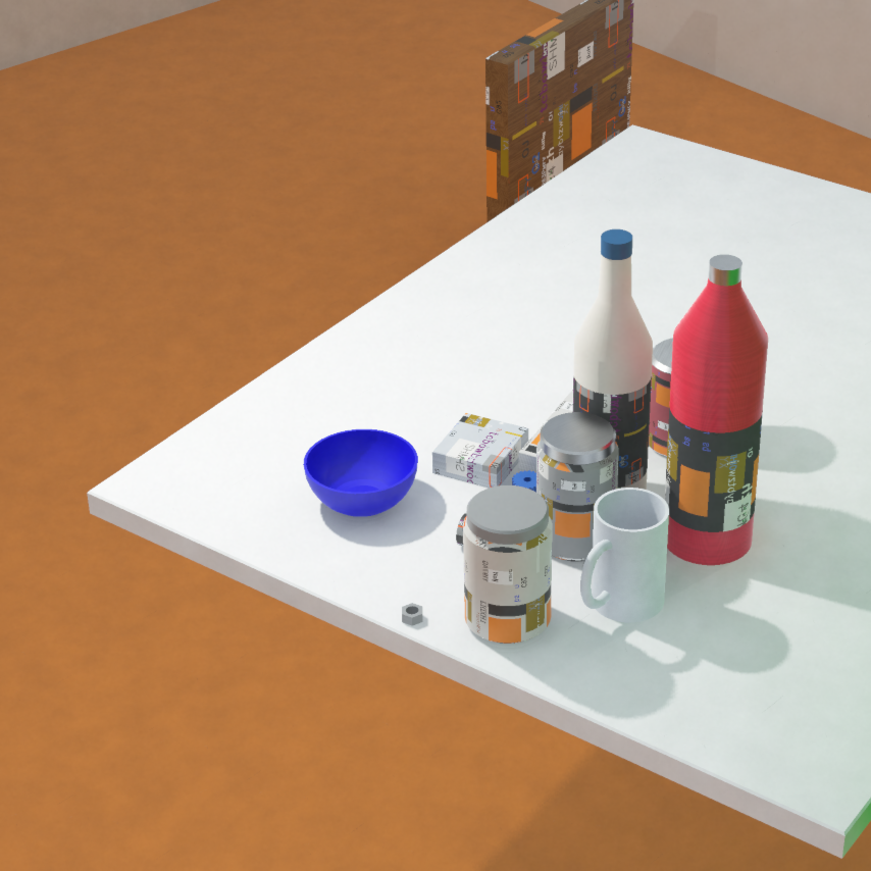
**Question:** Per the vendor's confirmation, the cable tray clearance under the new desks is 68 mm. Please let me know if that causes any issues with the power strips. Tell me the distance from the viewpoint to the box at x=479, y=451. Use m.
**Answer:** 2.08 m

